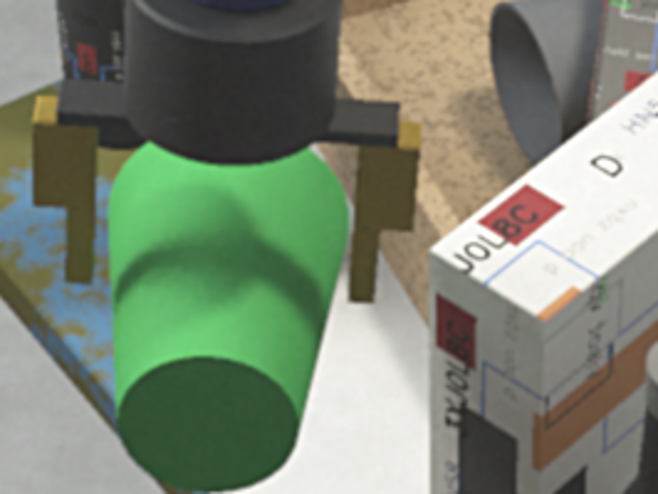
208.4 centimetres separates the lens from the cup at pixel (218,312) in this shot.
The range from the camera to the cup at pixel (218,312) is 208.4 centimetres.
